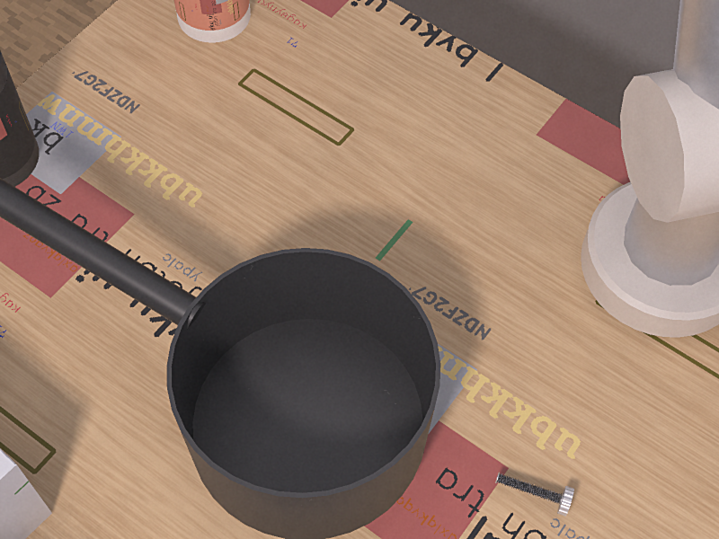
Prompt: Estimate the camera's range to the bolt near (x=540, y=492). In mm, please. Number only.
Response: 743

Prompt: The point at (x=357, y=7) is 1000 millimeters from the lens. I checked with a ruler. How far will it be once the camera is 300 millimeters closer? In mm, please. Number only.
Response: 700

